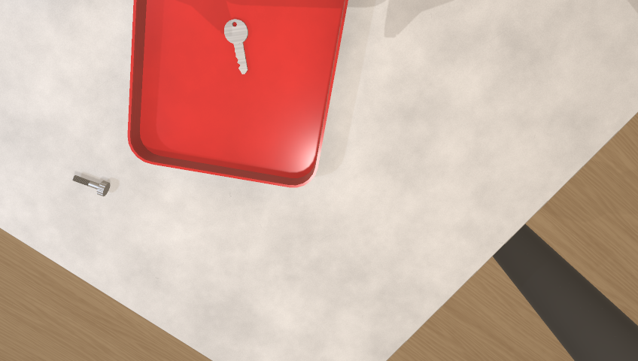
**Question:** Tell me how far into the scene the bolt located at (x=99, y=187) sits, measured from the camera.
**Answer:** Around 417mm.

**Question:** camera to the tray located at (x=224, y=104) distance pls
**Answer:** Maybe 403mm.

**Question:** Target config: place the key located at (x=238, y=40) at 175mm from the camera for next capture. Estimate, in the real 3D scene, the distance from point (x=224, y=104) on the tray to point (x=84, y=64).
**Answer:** That's roughly 129mm.

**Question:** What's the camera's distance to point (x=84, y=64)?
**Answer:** The camera is 397mm from point (x=84, y=64).

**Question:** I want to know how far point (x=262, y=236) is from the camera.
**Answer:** Maybe 446mm.

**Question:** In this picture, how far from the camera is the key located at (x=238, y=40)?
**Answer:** The camera is 383mm from the key located at (x=238, y=40).

